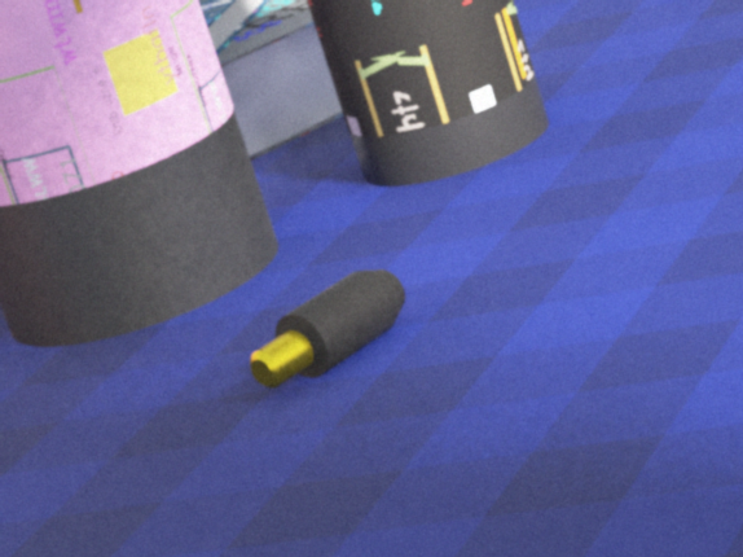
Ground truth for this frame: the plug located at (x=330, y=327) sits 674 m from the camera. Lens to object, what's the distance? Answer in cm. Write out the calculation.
674 m can't be right, so I'll go by the picture.
Actual size ≈ 1.6 cm
Edges: (308, 301), (346, 358)
Size in the image = √((346 − 308)² + (358 − 301)²) = 69 px
Focal length ≈ 2930 px
Distance = focal length × actual size ÷ size in the image = 2930 × 1.6 ÷ 69 = 67.9 cm
